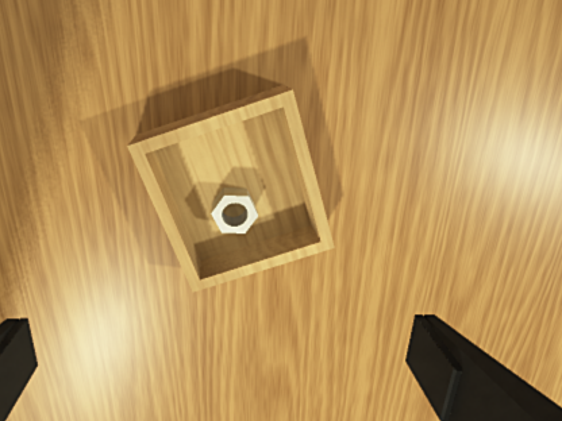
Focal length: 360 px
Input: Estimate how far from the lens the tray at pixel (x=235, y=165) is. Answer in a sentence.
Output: The camera sees the tray at pixel (x=235, y=165) at a depth of 225 millimeters.
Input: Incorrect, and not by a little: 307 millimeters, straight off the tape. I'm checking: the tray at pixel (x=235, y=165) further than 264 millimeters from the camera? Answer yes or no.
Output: Yes.
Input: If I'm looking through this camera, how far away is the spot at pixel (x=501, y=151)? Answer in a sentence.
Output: Along the camera's viewing axis, the spot at pixel (x=501, y=151) is 355 millimeters out.
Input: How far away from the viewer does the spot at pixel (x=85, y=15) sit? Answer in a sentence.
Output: Along the camera's viewing axis, the spot at pixel (x=85, y=15) is 237 millimeters out.
